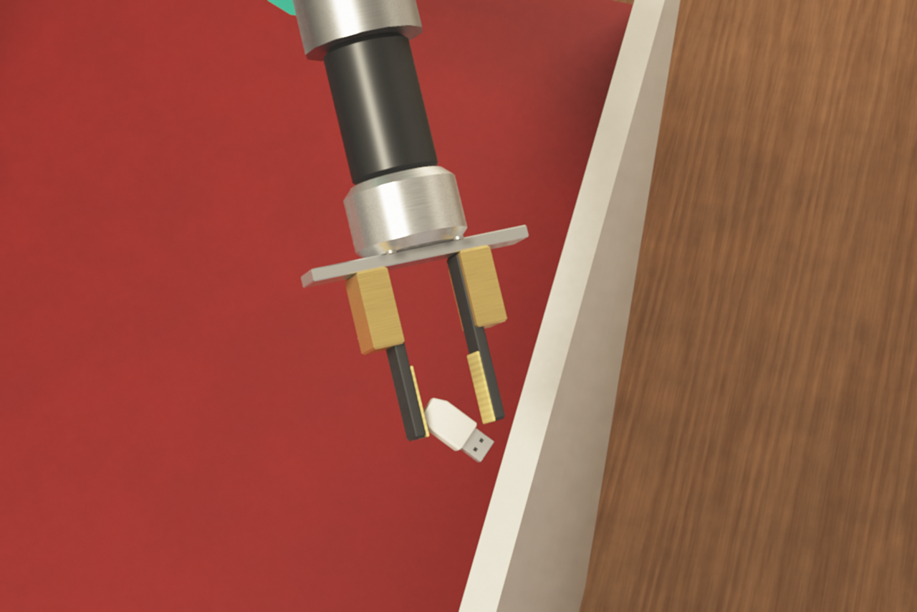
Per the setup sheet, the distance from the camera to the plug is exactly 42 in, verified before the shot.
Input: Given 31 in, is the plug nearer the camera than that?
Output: no
